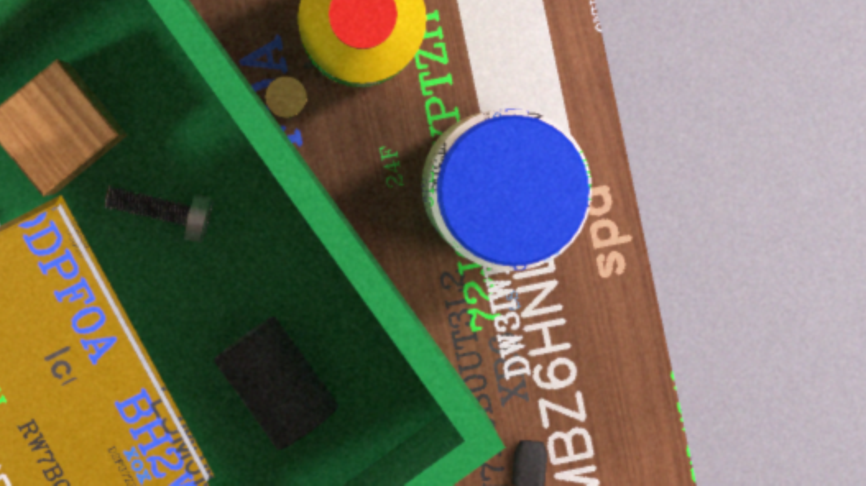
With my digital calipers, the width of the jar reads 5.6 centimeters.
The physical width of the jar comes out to 5.6 centimeters.
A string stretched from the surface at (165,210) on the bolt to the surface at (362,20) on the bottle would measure 12.1 centimeters.
